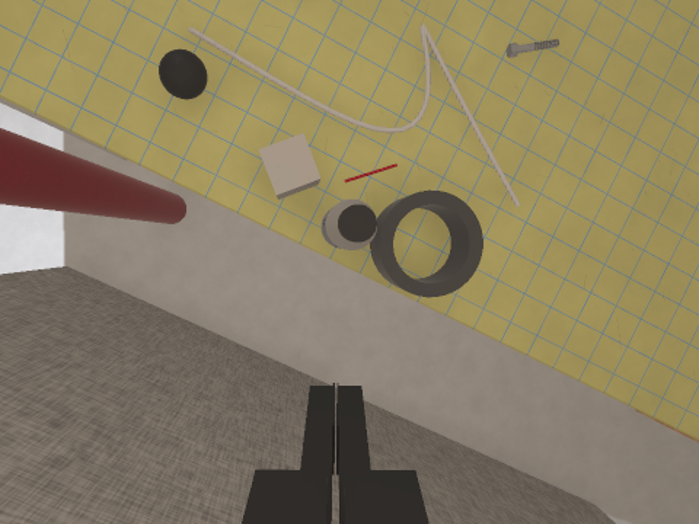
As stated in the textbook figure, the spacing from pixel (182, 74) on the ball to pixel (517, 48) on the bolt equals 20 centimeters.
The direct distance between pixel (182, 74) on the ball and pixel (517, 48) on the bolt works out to 20 centimeters.
